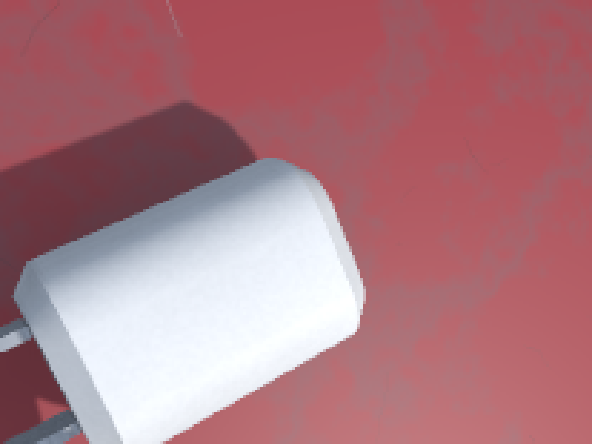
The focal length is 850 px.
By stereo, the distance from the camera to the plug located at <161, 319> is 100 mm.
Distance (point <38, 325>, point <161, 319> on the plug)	13 mm
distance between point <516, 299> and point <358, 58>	50 mm
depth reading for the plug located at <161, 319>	100 mm
